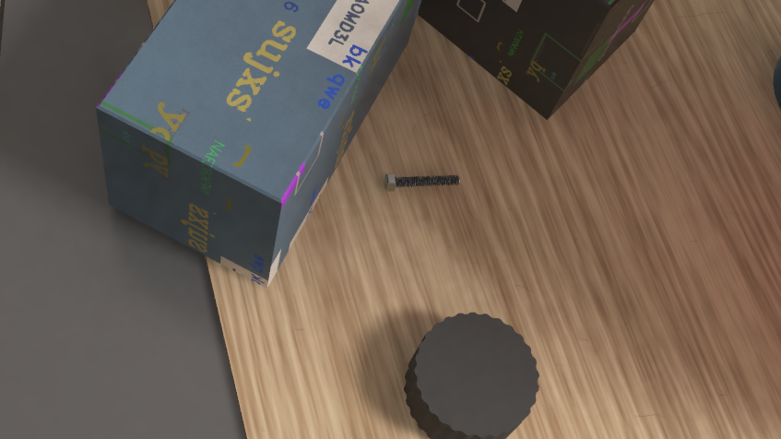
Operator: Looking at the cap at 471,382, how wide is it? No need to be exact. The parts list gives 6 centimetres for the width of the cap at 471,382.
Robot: 6 centimetres
